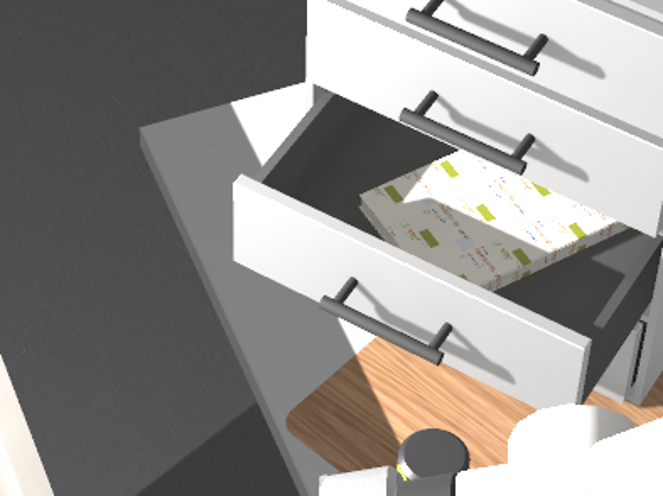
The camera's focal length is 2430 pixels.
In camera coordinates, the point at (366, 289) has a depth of 1.85m.
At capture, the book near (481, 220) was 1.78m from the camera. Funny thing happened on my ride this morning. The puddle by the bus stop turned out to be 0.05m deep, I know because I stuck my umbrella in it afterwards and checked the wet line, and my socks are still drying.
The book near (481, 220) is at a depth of 1.78m.
